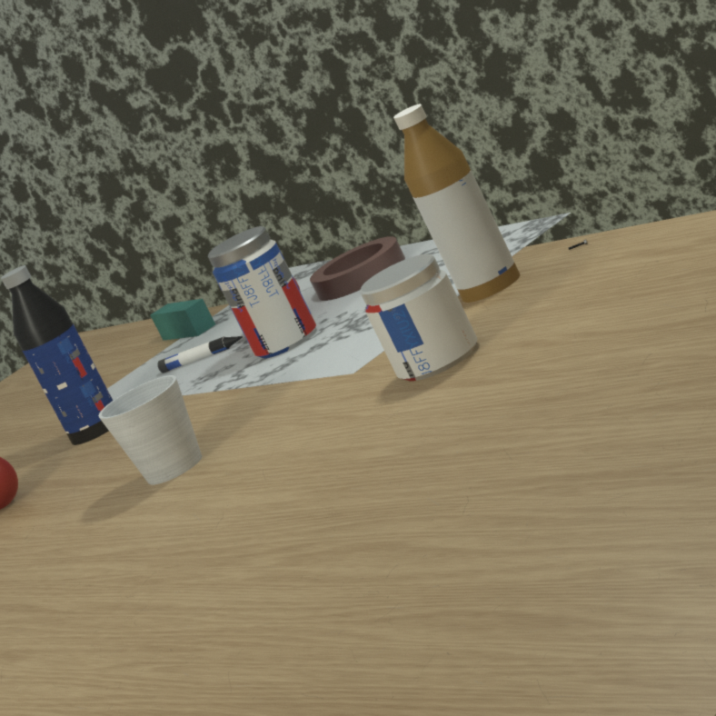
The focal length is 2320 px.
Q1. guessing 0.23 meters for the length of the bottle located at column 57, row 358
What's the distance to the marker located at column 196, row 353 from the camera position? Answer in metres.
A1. 2.65 meters

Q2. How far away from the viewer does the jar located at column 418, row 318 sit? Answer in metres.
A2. 2.13 meters

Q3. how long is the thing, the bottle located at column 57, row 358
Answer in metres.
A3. 0.2 meters

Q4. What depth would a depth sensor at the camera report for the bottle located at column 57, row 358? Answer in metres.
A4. 2.53 meters

